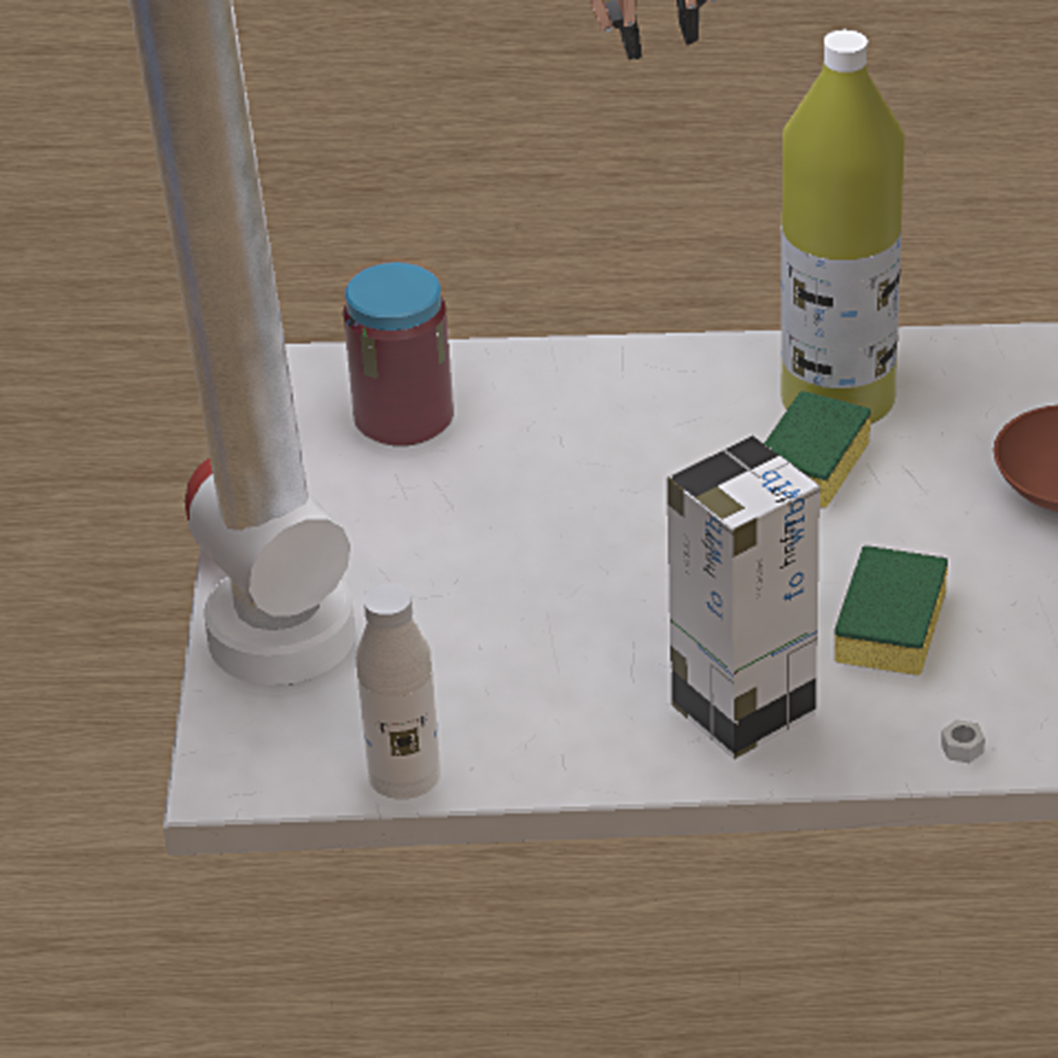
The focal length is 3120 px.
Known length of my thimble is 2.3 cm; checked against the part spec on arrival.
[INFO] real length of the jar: 13 cm
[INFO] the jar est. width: 7 cm
